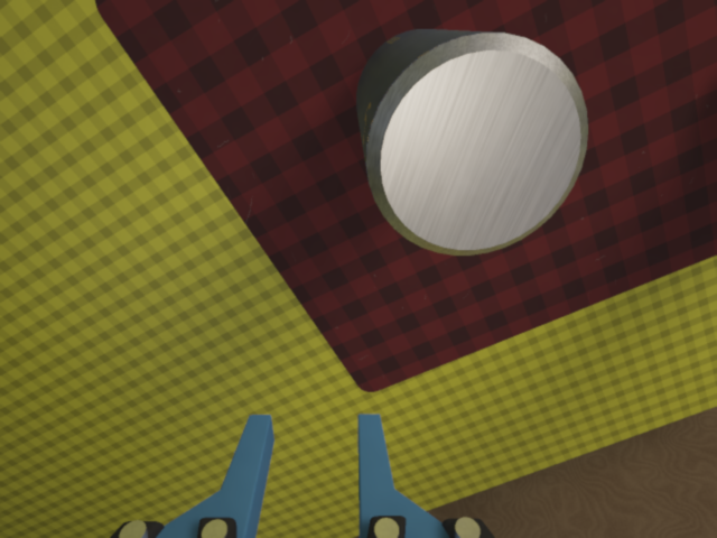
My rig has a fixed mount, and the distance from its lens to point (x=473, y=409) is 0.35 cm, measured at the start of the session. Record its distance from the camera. It looks closer to 0.35 metres, so I'd double-check that 0.35 cm.
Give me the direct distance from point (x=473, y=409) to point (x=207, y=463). around 0.22 metres
